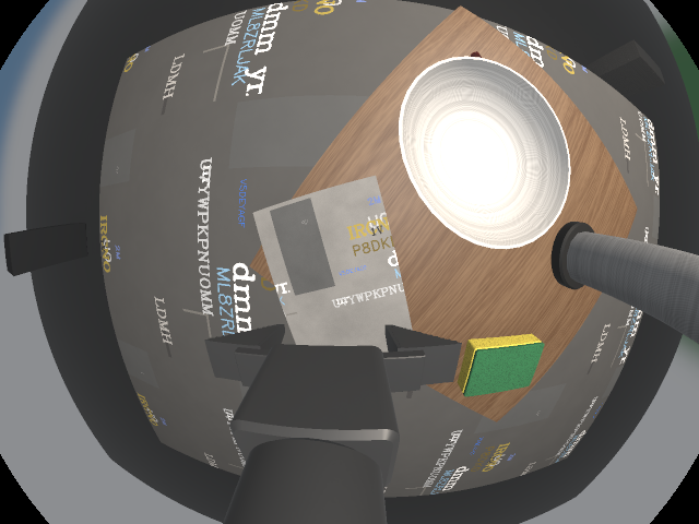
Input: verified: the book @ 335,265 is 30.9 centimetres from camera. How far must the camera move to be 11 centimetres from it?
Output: 19.9 centimetres
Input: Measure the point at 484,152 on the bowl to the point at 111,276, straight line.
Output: approx. 72.2 centimetres
